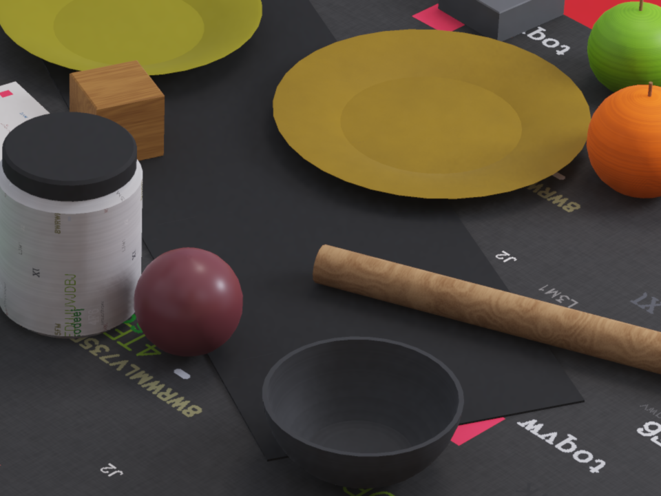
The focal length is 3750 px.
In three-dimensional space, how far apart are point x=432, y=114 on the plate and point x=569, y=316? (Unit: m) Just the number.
0.3
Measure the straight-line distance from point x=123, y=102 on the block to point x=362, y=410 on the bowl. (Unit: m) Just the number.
0.3
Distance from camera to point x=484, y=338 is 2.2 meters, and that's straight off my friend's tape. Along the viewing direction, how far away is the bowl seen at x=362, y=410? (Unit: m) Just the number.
2.1
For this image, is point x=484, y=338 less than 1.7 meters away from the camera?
No.
